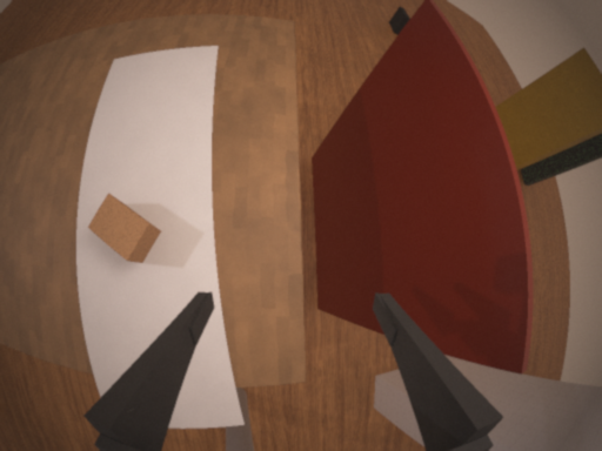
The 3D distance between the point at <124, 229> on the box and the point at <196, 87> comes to 269 millimetres.
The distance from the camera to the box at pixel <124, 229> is 244 millimetres.
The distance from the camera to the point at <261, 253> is 336 millimetres.
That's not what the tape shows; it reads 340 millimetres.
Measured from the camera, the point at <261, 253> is 340 millimetres away.
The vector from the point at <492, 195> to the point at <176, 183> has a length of 475 millimetres.
